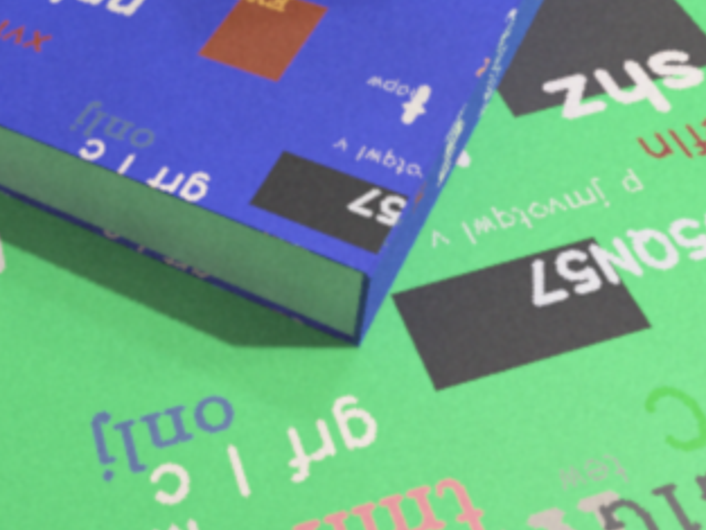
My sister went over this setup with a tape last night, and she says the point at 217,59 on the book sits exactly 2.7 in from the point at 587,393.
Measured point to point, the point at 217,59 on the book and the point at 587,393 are 2.7 in apart.
